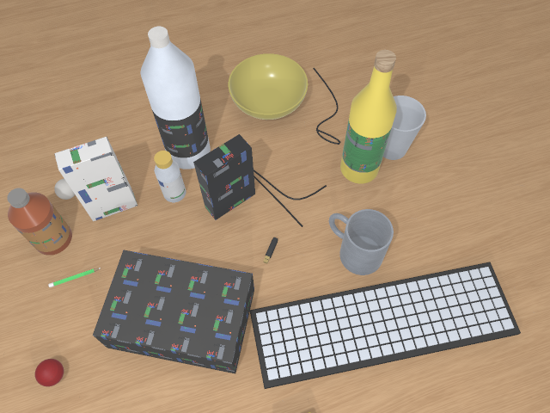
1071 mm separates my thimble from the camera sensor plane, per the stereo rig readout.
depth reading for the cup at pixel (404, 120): 1047 mm.
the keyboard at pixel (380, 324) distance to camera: 889 mm.
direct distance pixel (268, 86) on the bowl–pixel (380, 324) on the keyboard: 561 mm.
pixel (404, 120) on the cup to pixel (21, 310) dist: 784 mm.
